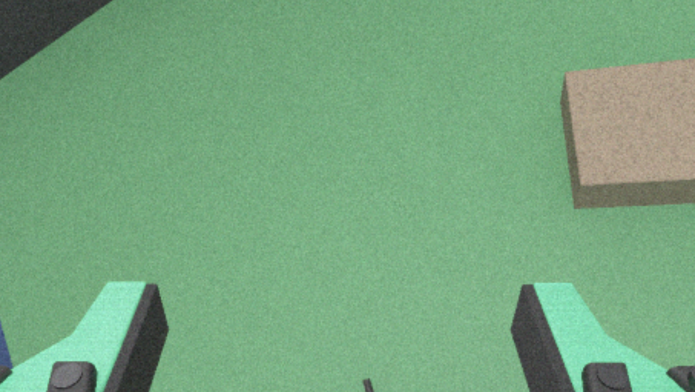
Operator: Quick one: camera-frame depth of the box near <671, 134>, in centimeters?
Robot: 35 cm.
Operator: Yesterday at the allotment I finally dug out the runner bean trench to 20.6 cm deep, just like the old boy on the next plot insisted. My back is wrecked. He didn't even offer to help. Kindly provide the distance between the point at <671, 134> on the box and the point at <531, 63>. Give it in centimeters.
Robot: 12.7 cm.
